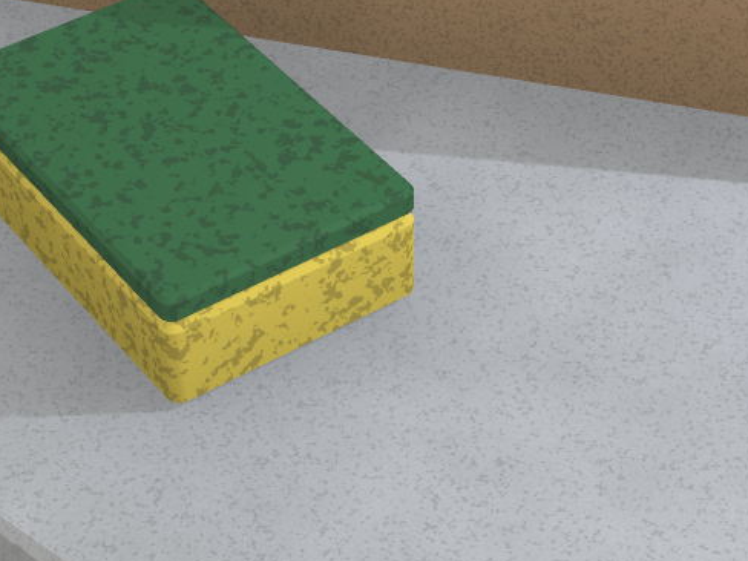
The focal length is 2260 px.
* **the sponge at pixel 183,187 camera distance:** 42.3 cm
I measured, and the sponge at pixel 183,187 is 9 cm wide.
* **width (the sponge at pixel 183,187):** 9 cm
